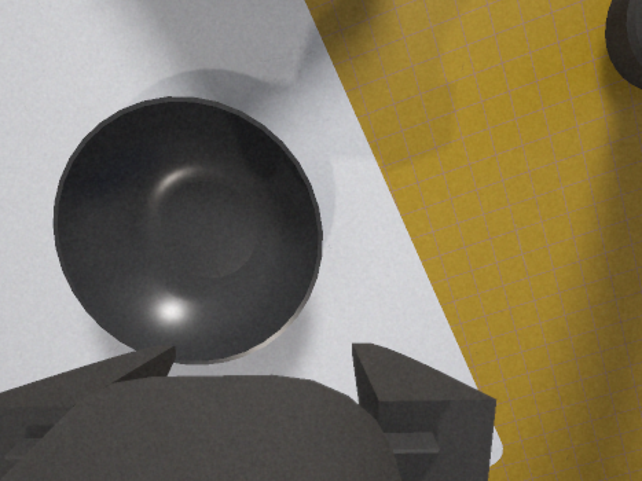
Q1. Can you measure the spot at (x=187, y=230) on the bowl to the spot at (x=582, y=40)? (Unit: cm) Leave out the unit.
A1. 30.6

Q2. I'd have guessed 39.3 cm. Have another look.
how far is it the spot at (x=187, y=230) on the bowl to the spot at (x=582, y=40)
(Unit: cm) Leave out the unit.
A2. 30.6

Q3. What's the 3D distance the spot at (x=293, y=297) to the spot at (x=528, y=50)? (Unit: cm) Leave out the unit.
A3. 23.3

